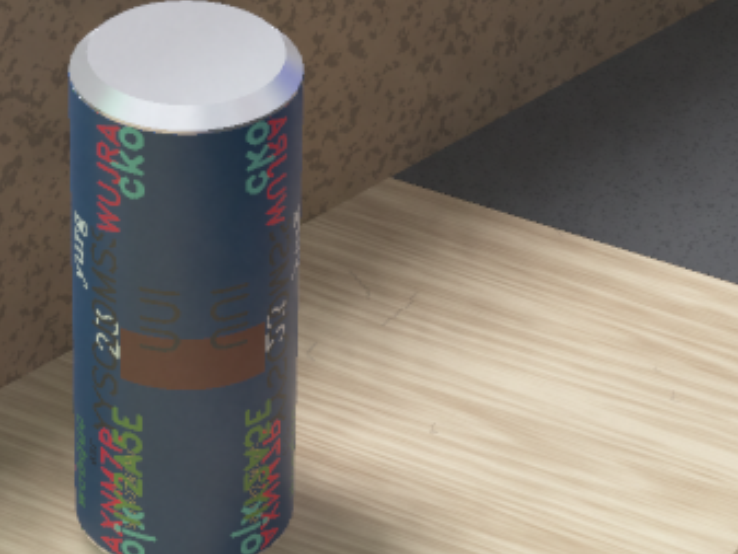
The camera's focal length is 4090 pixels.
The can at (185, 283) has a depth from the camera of 92.6 cm.
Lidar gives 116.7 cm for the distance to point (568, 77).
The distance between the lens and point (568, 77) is 116.7 cm.
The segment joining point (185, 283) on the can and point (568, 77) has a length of 26.7 cm.
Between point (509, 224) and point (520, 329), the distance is 4.9 cm.
